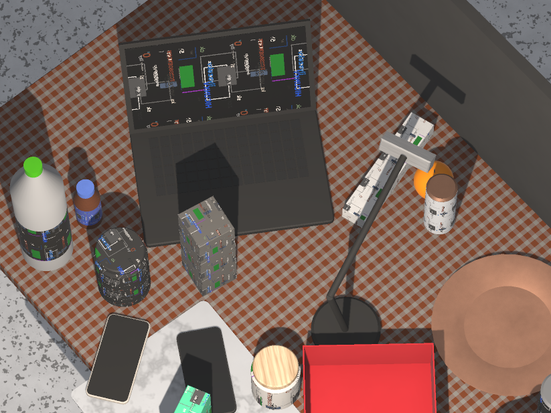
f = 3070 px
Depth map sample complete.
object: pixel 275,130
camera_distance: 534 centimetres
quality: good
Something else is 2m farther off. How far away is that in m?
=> 7.34m.
